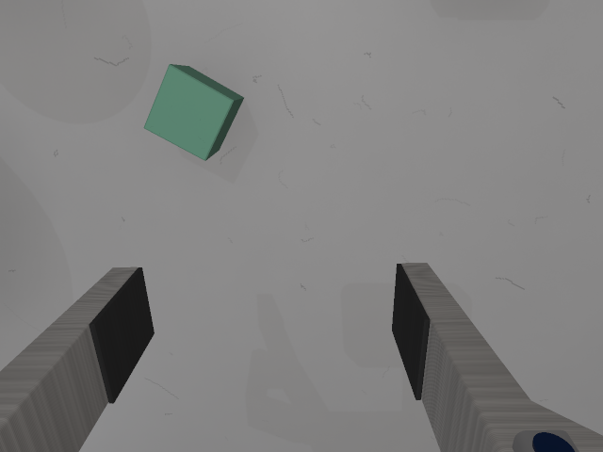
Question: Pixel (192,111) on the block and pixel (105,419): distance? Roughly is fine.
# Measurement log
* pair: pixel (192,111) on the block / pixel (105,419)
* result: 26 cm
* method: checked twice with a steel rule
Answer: Straight line: 26 cm.

